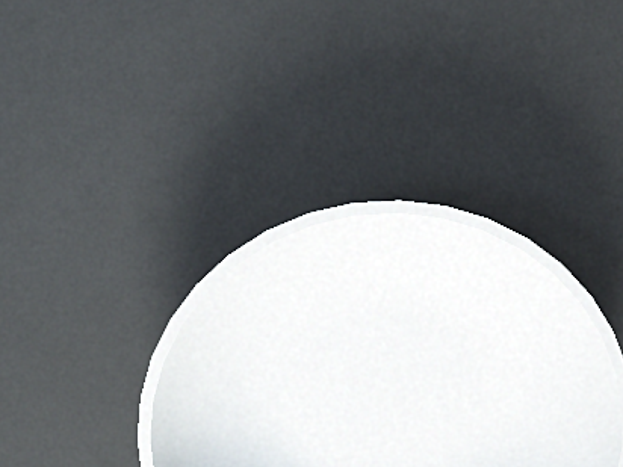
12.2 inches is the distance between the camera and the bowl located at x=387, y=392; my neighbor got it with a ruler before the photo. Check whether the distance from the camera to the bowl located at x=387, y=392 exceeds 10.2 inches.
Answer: yes
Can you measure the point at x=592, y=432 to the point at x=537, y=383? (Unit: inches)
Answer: Straight line: 1 inch.
